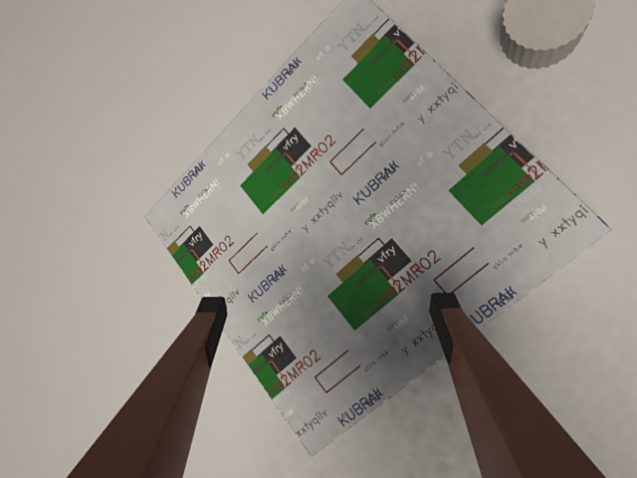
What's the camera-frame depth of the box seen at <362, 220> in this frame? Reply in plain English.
The distance between the lens and the box seen at <362, 220> is 21.6 centimetres.
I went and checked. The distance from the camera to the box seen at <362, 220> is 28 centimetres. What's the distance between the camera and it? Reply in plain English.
Relative to the camera, the box seen at <362, 220> sits at a depth of 28 centimetres.
